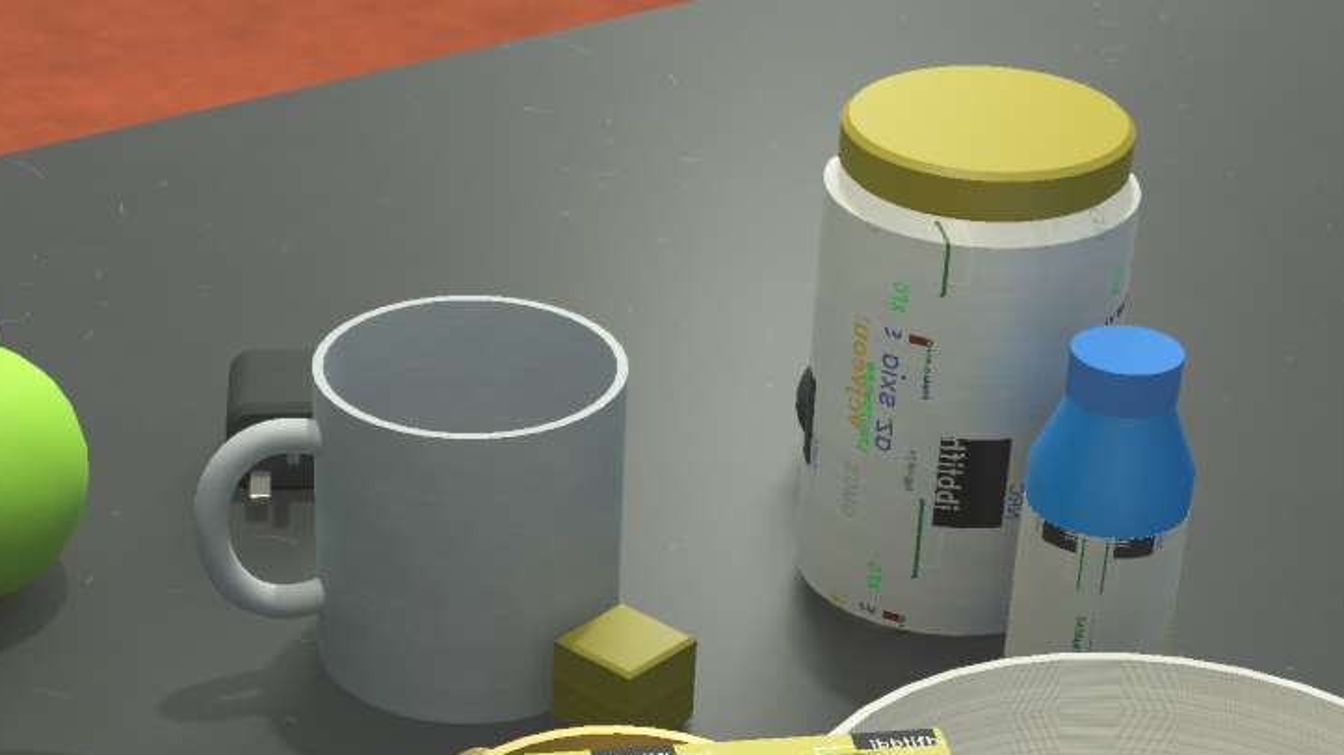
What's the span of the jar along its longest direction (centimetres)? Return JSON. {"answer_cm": 16.7}
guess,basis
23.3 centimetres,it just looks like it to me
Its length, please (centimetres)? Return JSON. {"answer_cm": 16.7}
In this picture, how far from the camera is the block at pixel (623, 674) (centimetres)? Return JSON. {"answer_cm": 84.5}
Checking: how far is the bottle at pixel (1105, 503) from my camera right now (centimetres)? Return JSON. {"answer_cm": 81.9}
